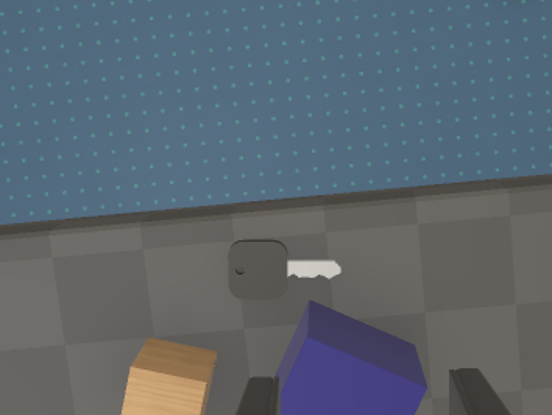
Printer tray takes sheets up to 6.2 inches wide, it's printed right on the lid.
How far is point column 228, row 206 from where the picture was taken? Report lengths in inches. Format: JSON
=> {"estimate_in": 15}
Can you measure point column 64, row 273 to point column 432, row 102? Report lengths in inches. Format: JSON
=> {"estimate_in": 37}
